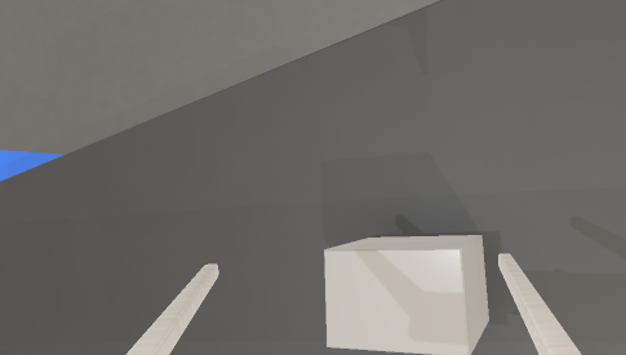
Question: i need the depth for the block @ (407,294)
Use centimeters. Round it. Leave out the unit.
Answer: 22

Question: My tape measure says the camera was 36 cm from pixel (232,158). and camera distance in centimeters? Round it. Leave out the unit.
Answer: 36

